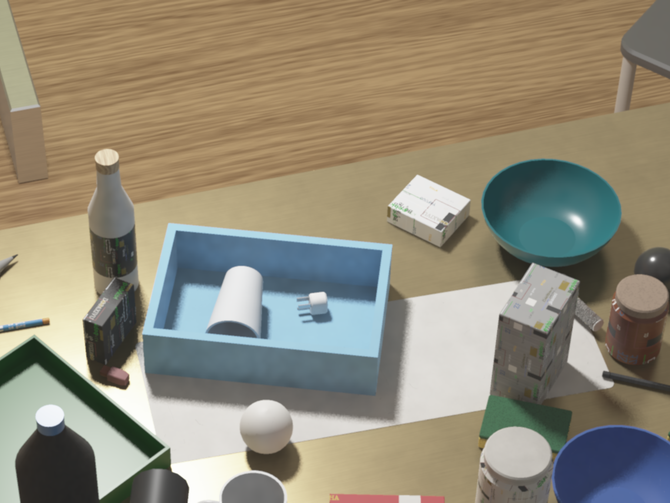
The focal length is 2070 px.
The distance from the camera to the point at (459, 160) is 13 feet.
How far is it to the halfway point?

6.5 feet

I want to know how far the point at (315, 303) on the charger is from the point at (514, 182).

1.6 feet

